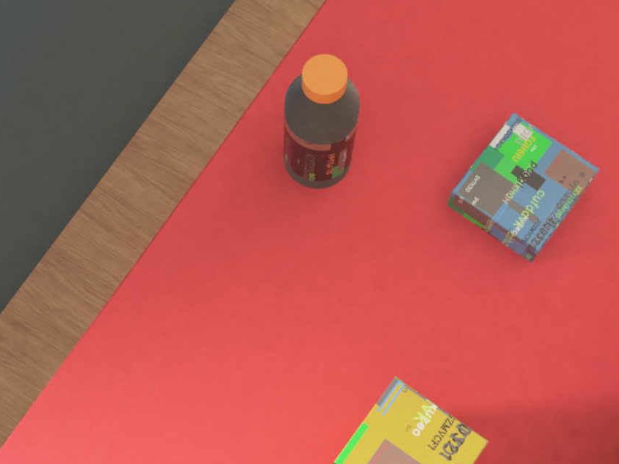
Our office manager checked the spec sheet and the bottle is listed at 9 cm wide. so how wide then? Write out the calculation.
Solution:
Physical size = 9.0 cm (as stated)
There's nothing to calculate: the width is 9.0 cm.
